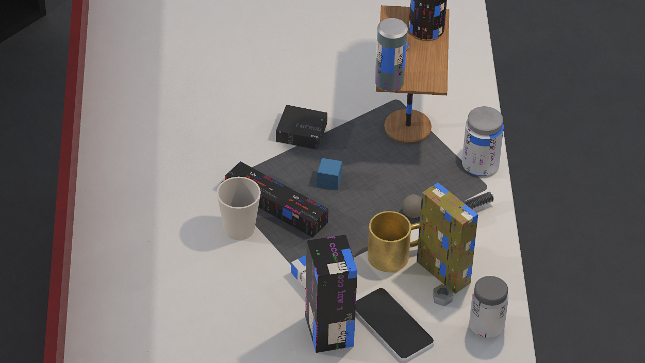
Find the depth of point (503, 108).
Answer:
~4.78 m
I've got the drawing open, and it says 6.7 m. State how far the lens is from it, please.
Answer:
6.7 m
